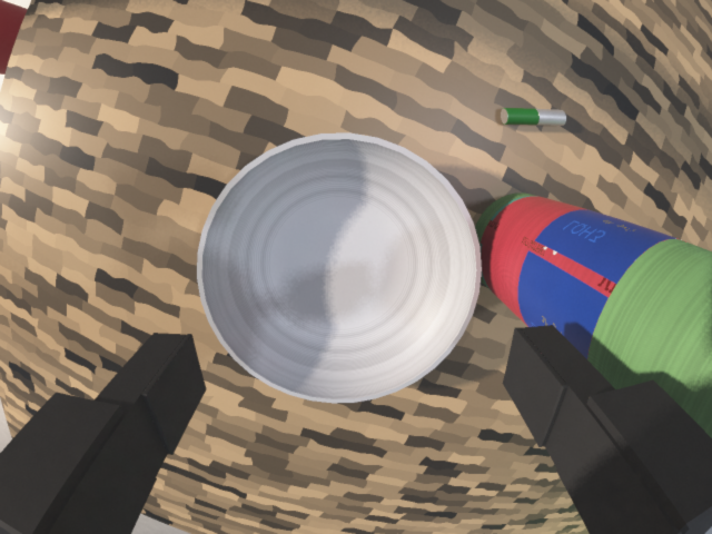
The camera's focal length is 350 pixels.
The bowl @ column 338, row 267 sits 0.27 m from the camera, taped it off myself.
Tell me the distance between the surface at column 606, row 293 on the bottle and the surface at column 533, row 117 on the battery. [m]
0.17 m
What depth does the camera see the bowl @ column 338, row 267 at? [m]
0.27 m
